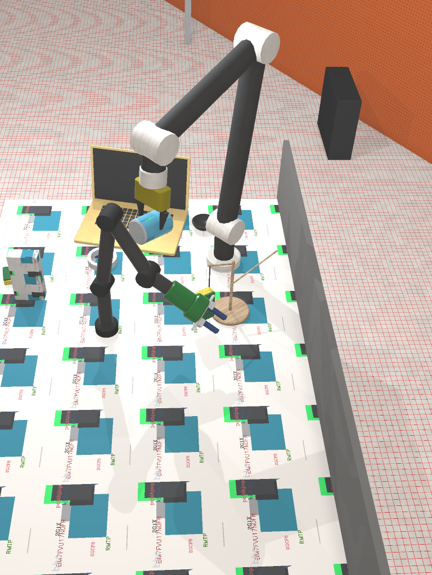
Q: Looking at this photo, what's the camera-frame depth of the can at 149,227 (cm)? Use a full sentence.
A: The distance from the camera to the can at 149,227 is 197 cm.
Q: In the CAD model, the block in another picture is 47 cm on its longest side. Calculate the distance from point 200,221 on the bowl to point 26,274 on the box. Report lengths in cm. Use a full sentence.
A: Measured in 3D, the distance from point 200,221 on the bowl to point 26,274 on the box is 68 cm.
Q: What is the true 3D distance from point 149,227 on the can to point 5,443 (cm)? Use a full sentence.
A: From point 149,227 on the can to point 5,443 it is 69 cm.
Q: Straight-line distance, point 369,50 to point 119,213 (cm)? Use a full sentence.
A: Taking depth into account, point 369,50 and point 119,213 are 285 cm apart.
